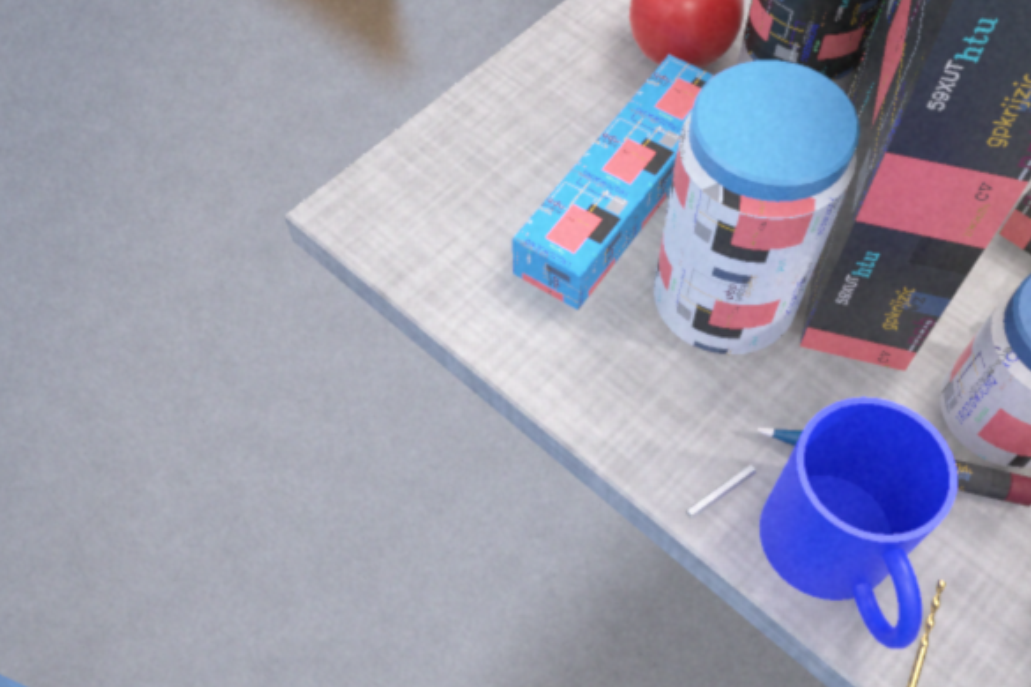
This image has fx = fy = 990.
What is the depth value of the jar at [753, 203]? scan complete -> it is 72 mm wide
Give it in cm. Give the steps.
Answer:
True span: about 7.2 cm (given)
Edges: (674, 175), (825, 237)
Span in pixels = sqrt((825 - 674)^2 + (237 - 175)^2) = 163 px
Distance = focal length * true span / span in pixels = 990 * 7.2 / 163 = 43.7 cm
